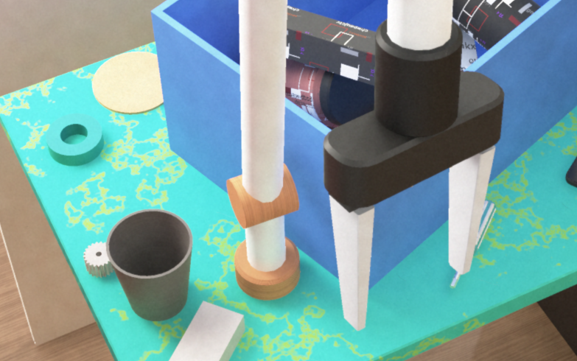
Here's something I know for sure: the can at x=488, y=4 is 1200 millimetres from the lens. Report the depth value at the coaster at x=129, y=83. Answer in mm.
1327 millimetres

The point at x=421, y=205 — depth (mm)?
1157 millimetres

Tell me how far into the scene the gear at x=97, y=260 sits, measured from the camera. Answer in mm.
1180 millimetres

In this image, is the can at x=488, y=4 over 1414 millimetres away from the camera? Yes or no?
no

